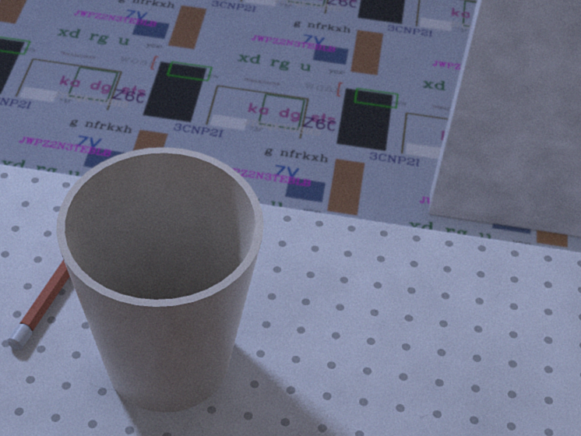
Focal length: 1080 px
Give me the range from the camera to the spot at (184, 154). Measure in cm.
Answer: 41.7
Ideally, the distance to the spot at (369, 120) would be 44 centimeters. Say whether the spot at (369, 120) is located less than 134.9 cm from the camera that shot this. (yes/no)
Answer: No
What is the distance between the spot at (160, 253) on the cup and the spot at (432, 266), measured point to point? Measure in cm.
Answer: 13.3
